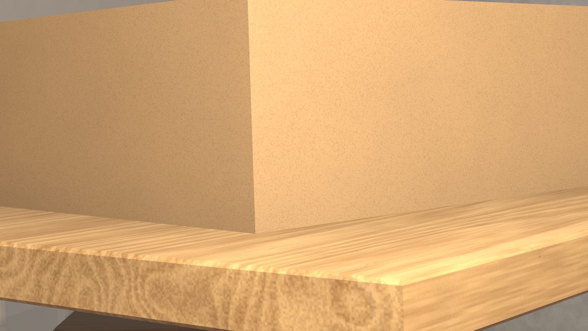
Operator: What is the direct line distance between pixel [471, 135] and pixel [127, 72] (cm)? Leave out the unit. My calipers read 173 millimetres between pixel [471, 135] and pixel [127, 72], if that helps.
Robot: 17.3
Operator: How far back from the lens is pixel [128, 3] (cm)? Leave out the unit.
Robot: 408.1
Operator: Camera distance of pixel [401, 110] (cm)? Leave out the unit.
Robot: 55.1
